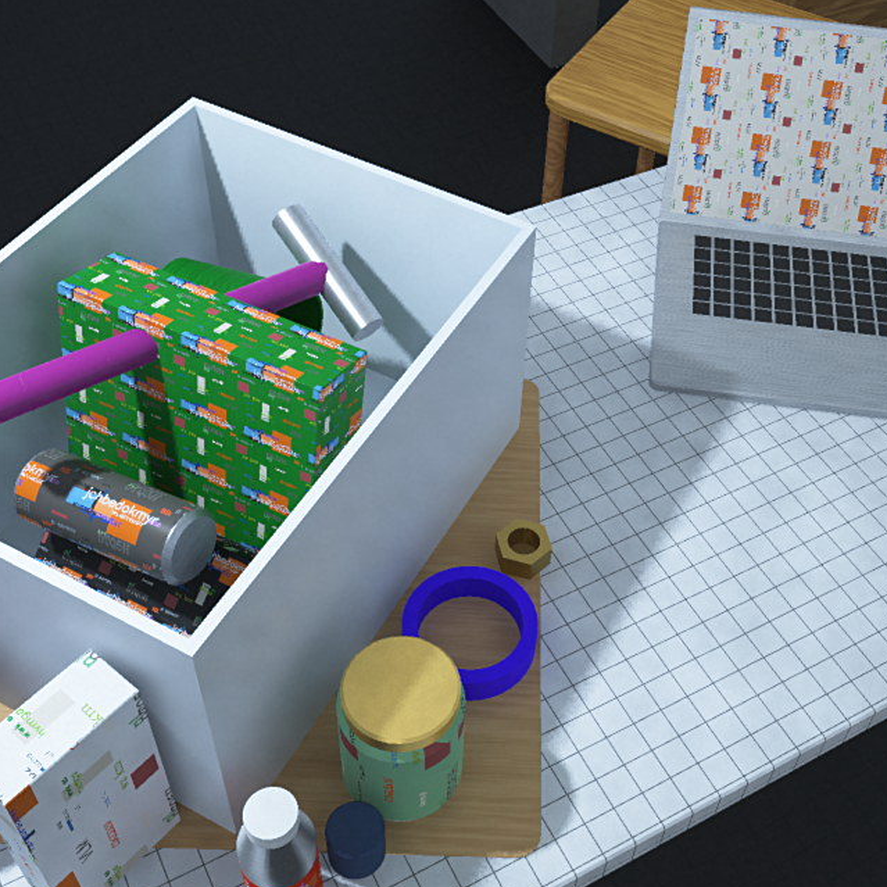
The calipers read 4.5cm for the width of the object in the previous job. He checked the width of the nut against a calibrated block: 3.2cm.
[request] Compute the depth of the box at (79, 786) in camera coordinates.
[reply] 53.1cm
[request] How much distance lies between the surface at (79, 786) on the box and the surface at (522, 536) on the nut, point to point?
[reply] 29.4cm
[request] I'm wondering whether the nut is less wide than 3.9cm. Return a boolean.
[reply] True
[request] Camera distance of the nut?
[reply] 74.5cm
